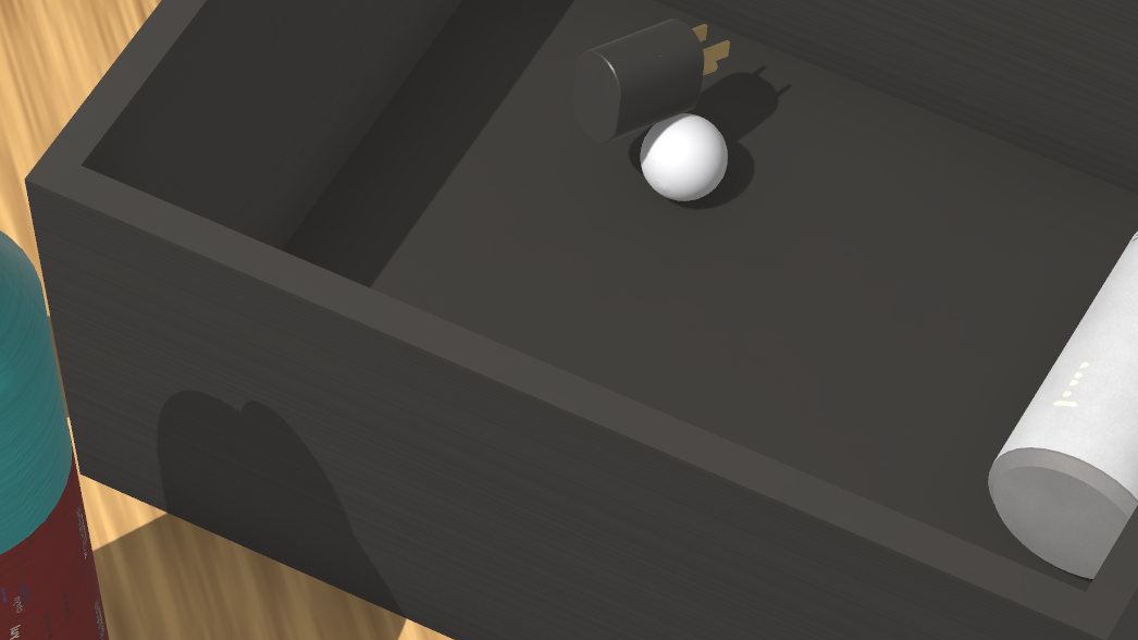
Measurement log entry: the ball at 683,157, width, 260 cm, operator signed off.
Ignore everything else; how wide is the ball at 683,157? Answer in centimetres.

I think there's been a mix-up: it looks like 3 cm, not 260 cm.

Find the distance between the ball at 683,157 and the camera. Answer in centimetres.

205 cm.

